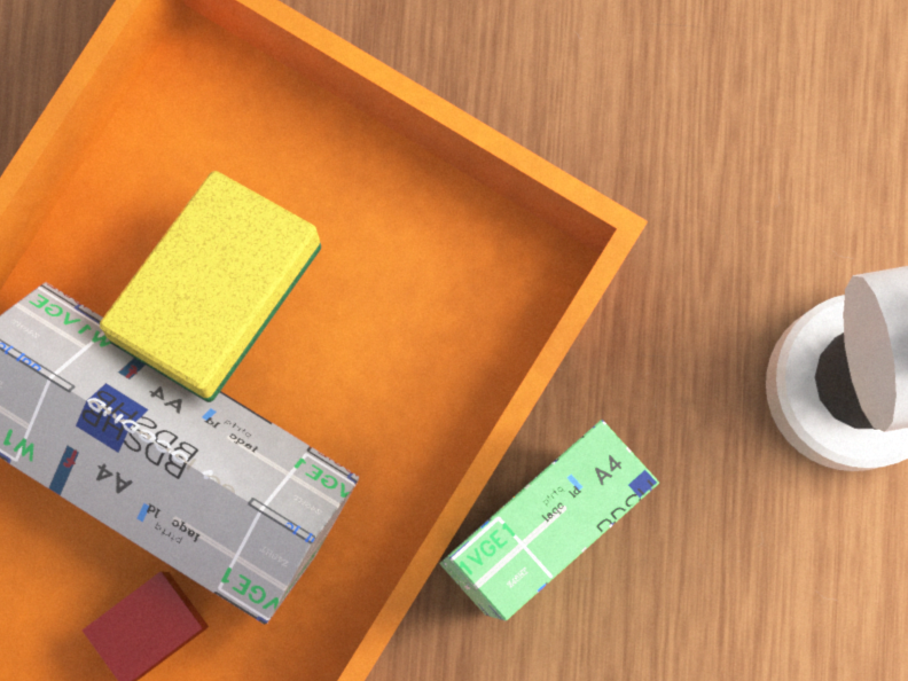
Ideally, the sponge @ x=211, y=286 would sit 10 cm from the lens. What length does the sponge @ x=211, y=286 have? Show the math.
Depth ~ 90.1 cm
Edge pixels: (151, 369), (270, 201)
Span in the image = sqrt((270 - 151)**2 + (369 - 201)**2) = 206 px
Focal length ~ 1730 px
Real span = depth * span in the image / focal length = 90.1 * 206 / 1730 = 10.7 cm
